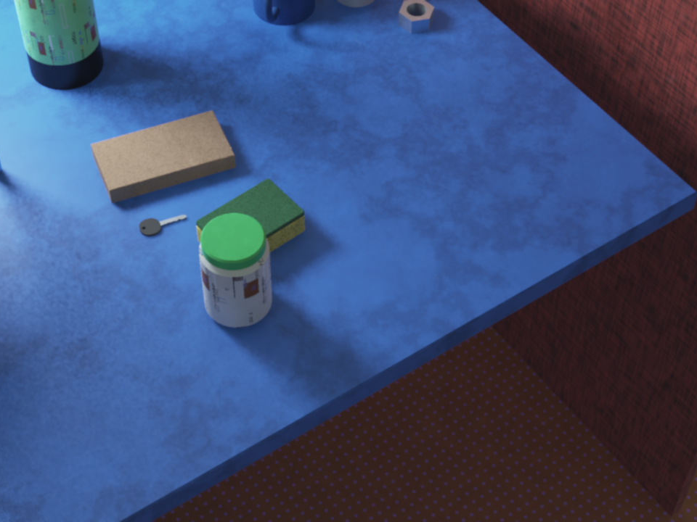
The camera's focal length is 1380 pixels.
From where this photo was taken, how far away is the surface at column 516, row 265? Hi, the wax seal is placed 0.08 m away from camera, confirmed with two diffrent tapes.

Approx. 1.47 m.

